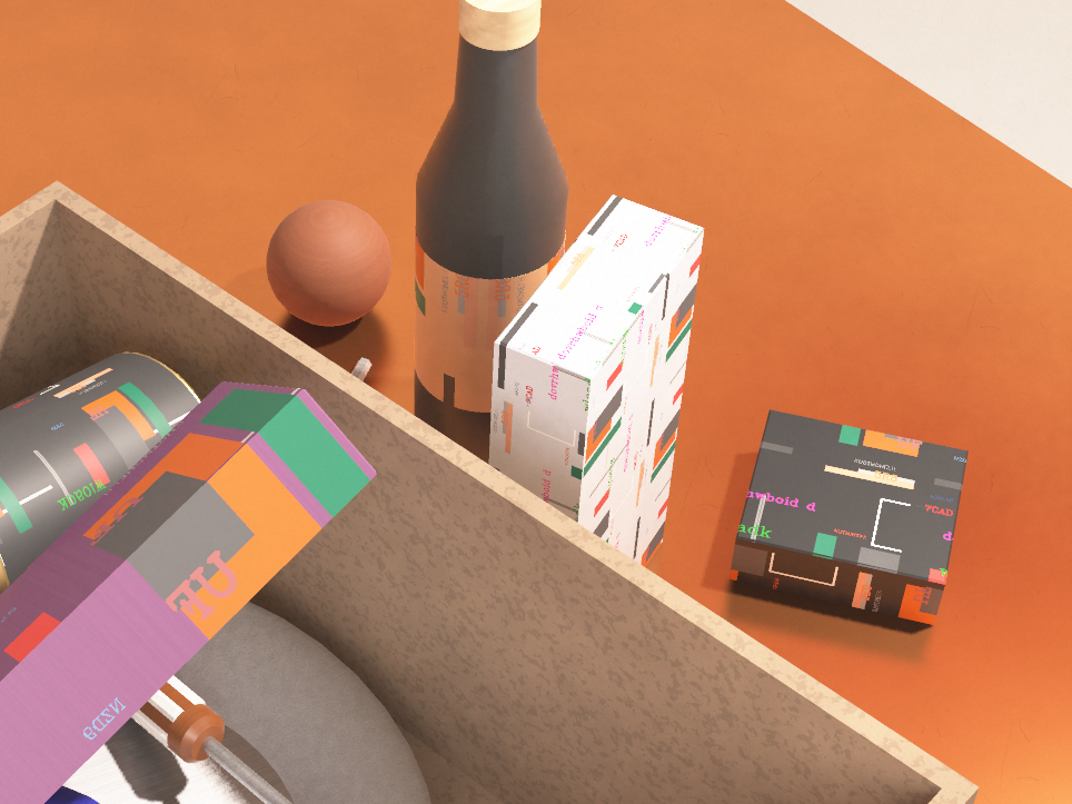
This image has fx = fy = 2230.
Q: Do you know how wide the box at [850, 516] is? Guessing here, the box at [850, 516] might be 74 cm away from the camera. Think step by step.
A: Distance from the camera: about 90.5 cm
Edge pixels: (747, 495), (952, 538)
Size in the image = sqrt((952 - 747)^2 + (538 - 495)^2) = 209 px
Physical size = distance from the camera * size in the image / focal length = 90.5 * 209 / 2230 = 8.5 cm
